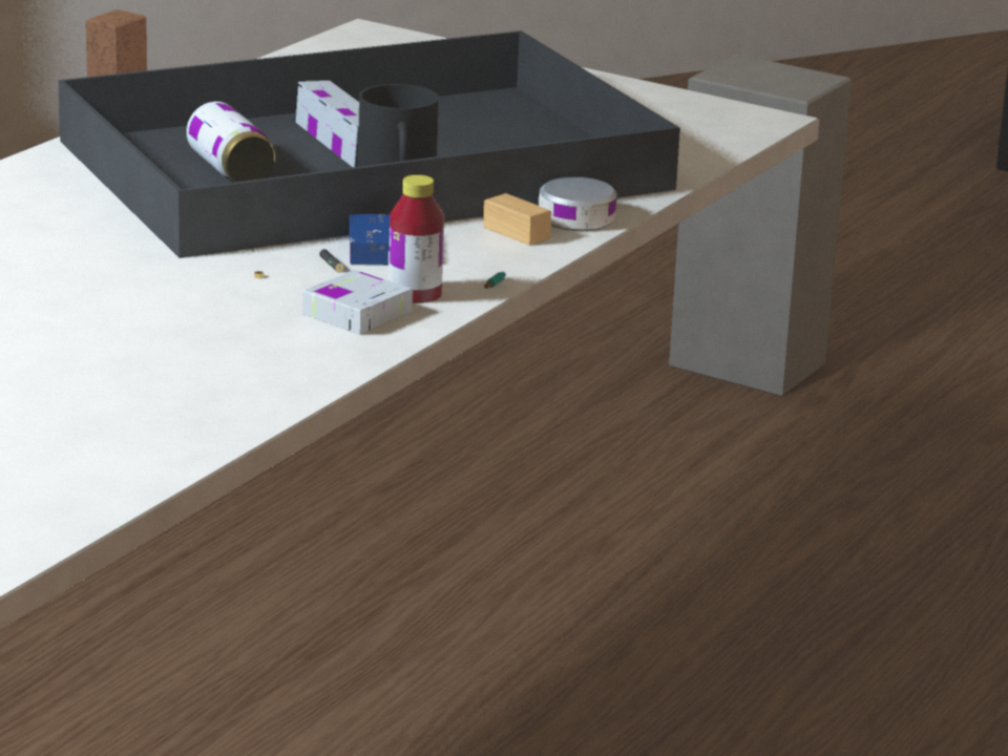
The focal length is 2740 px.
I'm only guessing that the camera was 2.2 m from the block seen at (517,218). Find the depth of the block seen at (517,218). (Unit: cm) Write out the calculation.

Real size ≈ 4.3 cm
Endpoints: (510, 238), (524, 200)
Size in the image = √((524 − 510)² + (238 − 200)²) = 40 px
Depth = focal length × real size ÷ size in the image = 2740 × 4.3 ÷ 40 = 294.6 cm
